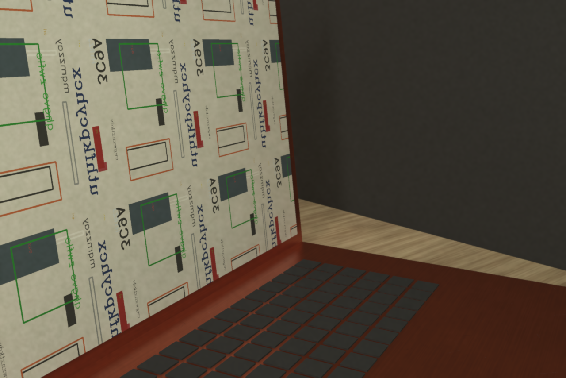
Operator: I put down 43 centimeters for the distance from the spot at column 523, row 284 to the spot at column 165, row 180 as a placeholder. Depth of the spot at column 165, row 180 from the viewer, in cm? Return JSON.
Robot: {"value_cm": 42}
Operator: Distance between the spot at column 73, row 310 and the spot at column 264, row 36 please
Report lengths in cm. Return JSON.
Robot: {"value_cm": 27.7}
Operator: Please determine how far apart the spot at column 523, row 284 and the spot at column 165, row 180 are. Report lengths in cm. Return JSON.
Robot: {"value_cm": 27.4}
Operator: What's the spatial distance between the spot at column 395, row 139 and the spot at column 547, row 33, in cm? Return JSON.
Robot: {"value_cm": 18.2}
